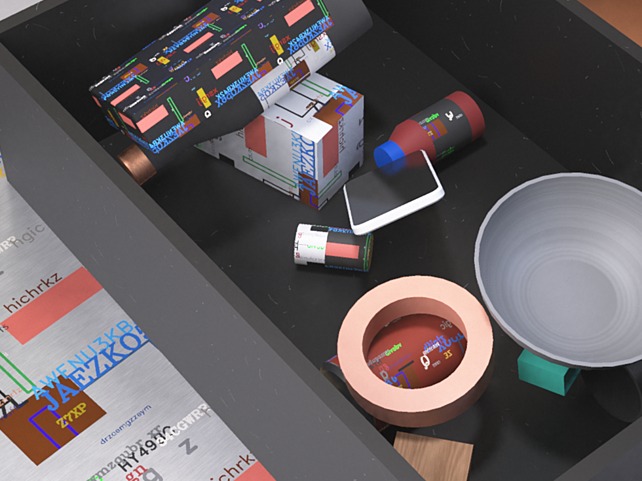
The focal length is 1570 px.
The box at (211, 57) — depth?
About 117.9 cm
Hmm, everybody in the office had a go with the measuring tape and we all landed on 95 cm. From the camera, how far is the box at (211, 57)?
95 cm
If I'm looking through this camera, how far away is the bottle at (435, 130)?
About 108.2 cm
